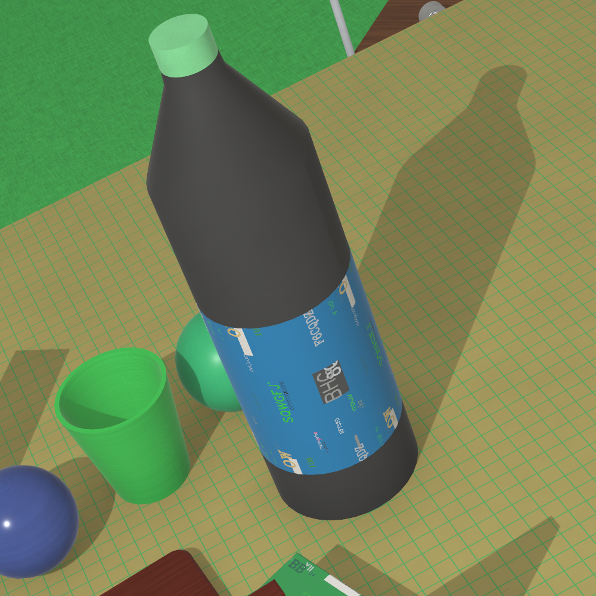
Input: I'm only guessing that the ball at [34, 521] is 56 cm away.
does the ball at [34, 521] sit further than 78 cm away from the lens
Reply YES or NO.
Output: YES
